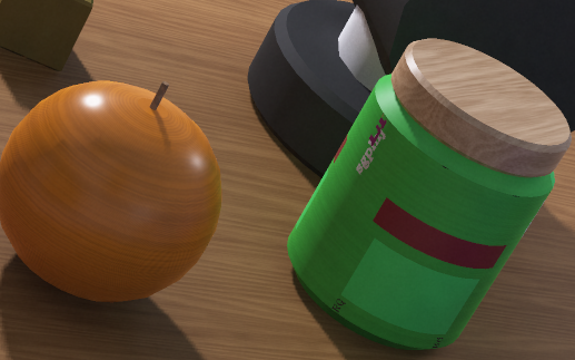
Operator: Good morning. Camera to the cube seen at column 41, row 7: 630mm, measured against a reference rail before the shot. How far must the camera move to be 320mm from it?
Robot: 310mm.
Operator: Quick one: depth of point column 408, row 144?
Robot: 565mm.
